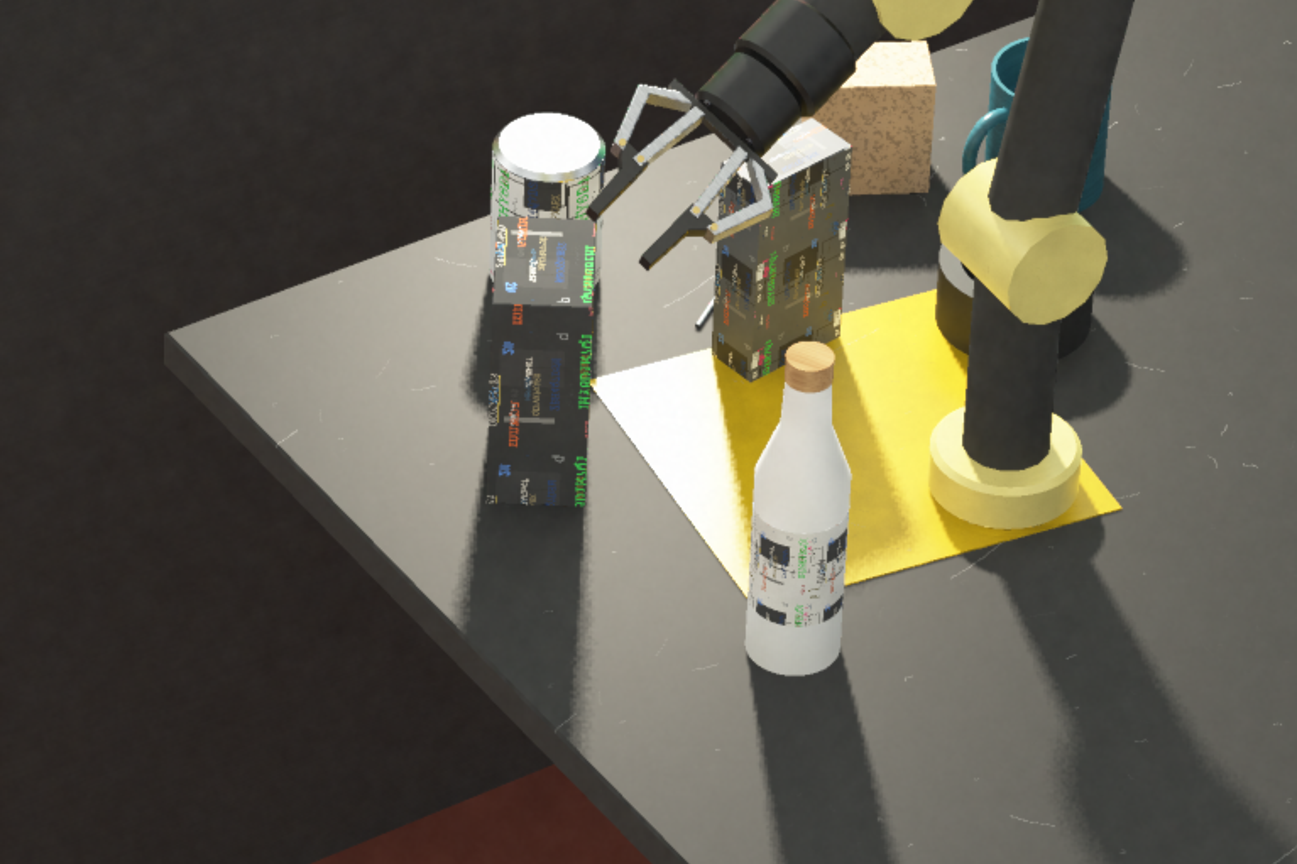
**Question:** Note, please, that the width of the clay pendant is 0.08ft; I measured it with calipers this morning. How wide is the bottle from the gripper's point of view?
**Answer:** 0.2ft

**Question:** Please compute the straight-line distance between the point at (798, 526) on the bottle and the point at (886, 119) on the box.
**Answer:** 1.7ft

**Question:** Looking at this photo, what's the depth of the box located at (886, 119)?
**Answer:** 17.7ft

